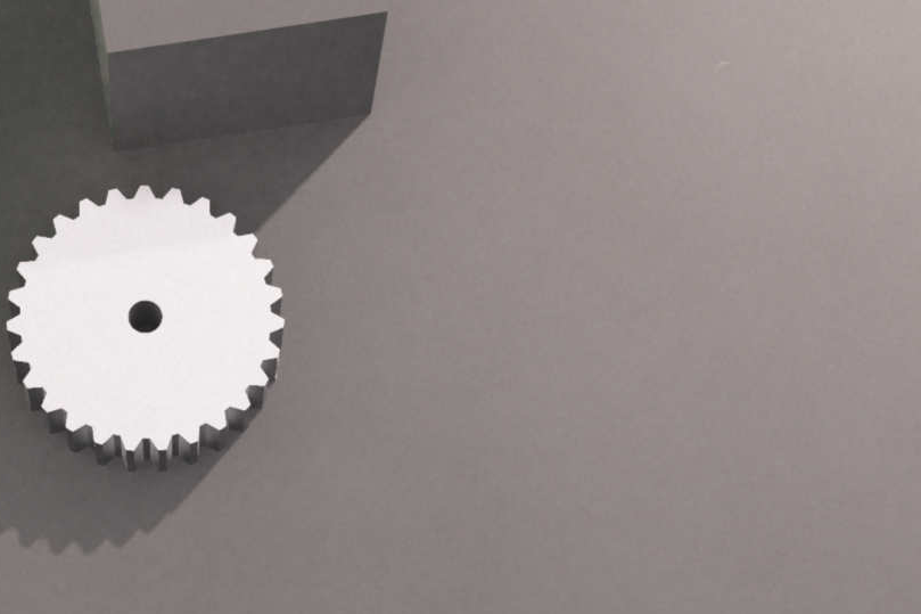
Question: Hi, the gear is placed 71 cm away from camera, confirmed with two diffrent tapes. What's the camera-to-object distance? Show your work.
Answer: Distance from the camera = 71.0 cm (from the question)
So the depth is 71.0 cm.
